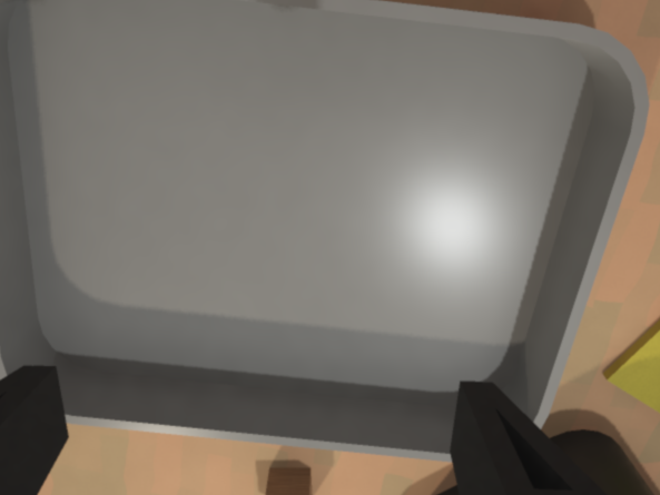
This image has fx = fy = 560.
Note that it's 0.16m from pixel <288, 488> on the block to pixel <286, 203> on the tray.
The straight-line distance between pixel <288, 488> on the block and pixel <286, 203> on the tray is 0.16m.
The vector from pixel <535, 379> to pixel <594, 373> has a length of 0.05m.
